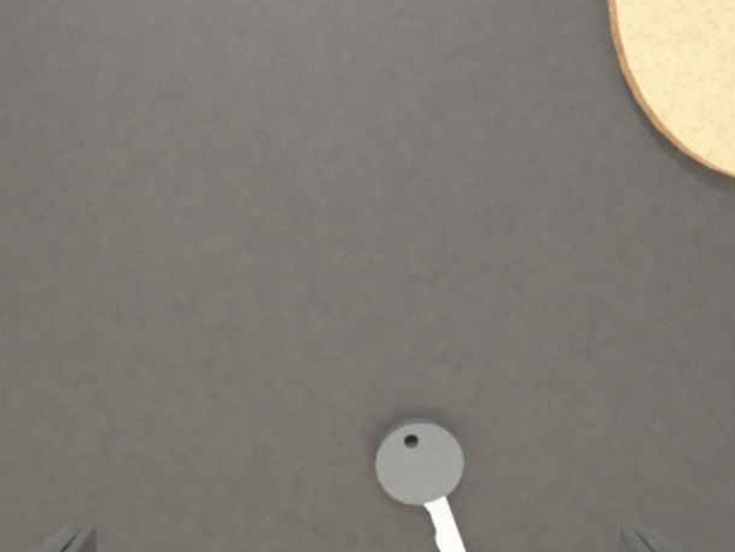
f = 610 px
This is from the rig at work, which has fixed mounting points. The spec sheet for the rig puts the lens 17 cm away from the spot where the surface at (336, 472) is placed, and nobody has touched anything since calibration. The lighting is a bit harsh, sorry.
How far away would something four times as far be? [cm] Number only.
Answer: 68
